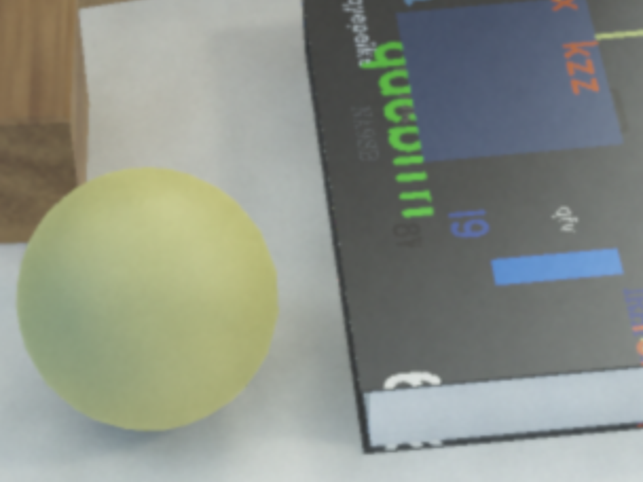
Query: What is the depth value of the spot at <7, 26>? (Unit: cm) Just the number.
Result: 70
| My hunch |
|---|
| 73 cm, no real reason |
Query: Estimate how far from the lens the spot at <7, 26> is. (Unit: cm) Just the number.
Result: 70
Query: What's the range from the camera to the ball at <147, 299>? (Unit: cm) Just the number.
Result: 61
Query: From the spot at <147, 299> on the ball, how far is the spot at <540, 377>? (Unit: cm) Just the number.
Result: 9
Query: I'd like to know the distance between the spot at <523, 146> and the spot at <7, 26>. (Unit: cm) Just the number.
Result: 12
